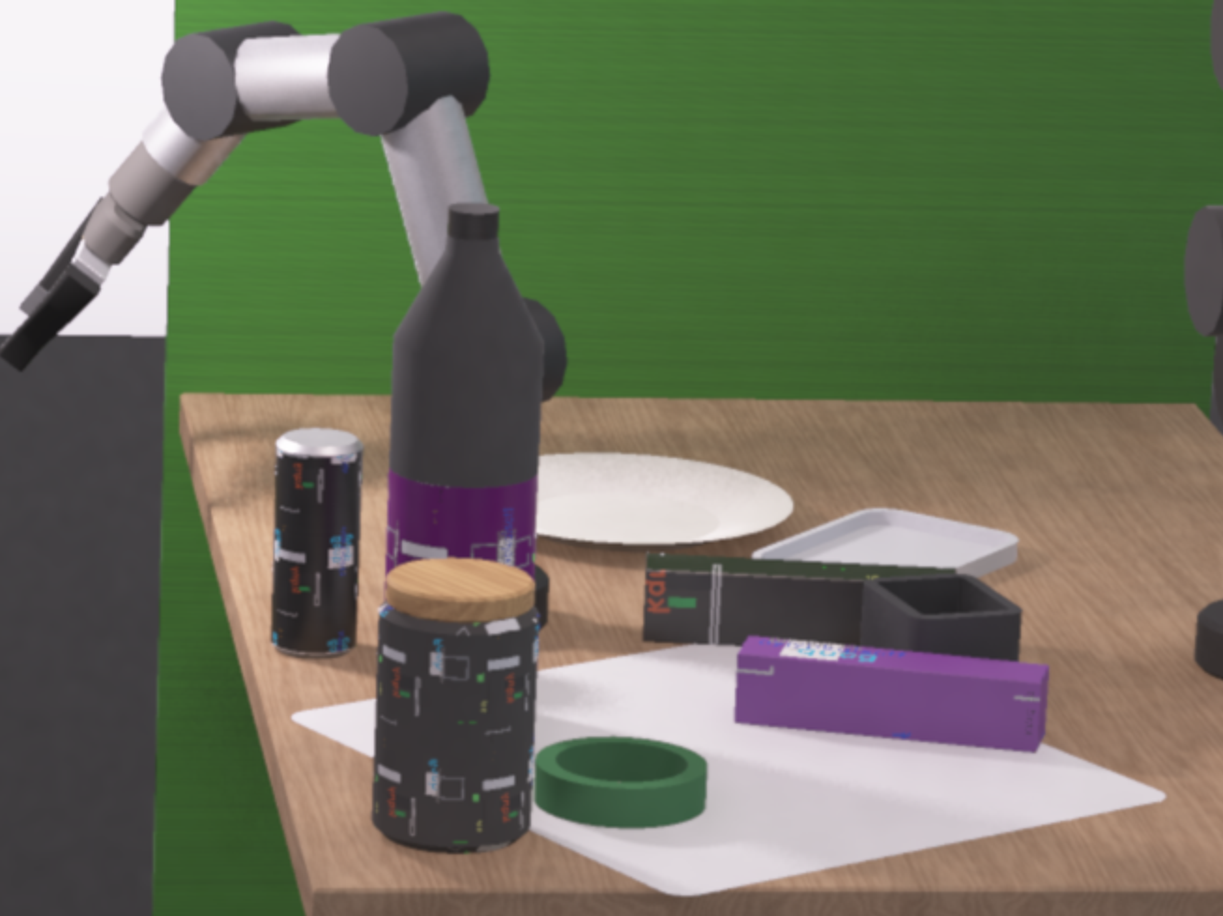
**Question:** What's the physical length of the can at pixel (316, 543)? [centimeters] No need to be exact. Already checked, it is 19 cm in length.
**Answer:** 19

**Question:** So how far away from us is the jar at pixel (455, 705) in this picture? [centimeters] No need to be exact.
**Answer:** 467

